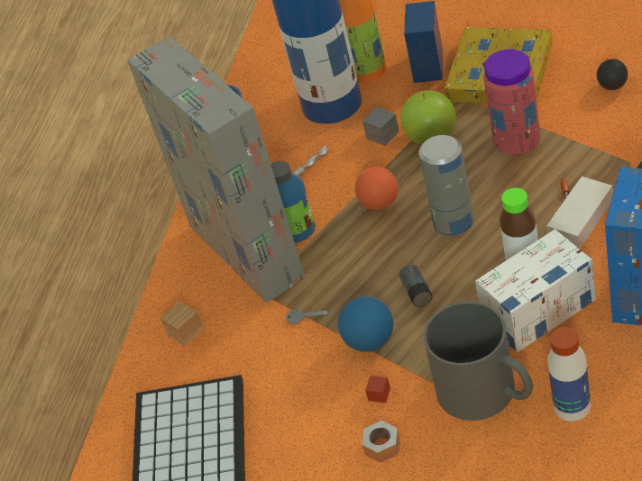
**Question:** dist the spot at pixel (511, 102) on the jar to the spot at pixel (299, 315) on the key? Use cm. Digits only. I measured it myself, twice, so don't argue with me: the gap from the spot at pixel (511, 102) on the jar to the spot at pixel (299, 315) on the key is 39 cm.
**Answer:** 39

